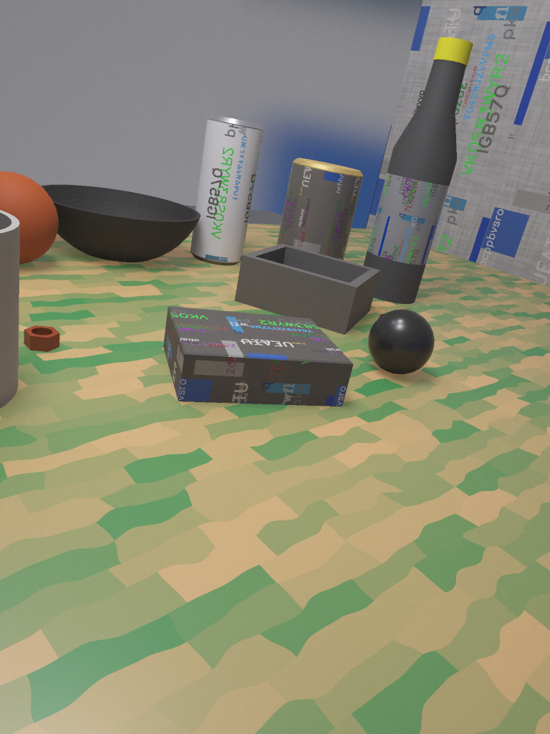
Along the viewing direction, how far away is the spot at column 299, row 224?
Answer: 56.5 cm.
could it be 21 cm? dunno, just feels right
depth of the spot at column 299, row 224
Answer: 56.5 cm.
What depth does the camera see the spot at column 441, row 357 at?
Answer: 42.4 cm.
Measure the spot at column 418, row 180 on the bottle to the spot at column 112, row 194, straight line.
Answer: 30.1 cm.
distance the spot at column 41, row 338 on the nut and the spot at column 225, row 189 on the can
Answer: 28 cm.
